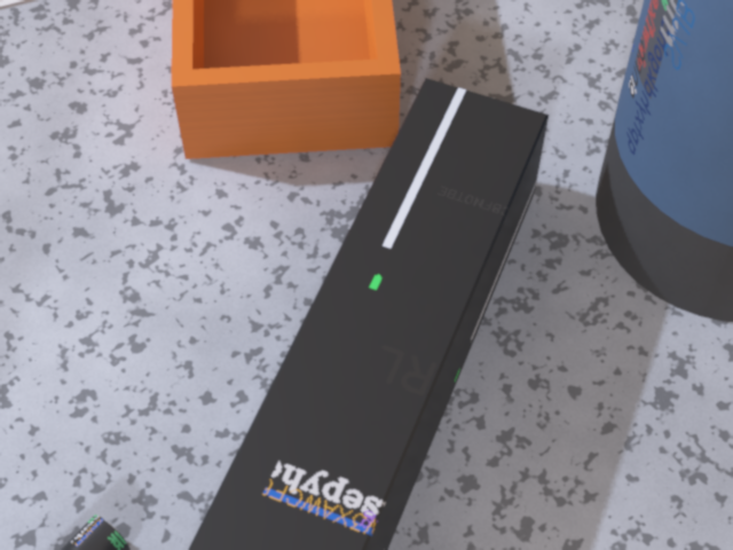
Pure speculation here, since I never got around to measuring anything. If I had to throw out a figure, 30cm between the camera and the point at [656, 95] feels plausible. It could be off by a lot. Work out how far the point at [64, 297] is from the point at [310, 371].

approximately 10.7cm

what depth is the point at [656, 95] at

approximately 34.9cm

